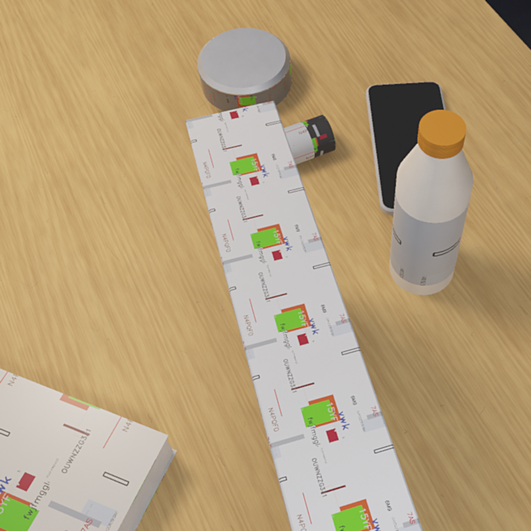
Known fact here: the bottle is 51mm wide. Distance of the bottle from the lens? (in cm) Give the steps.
True size = 5.1 cm (from the question)
Endpoints: (395, 194), (467, 209)
Size in pixels = sqrt((467 - 395)**2 + (209 - 194)**2) = 74 px
Focal length ~ 790 px
Depth = focal length * true size / size in pixels = 790 * 5.1 / 74 = 54.4 cm
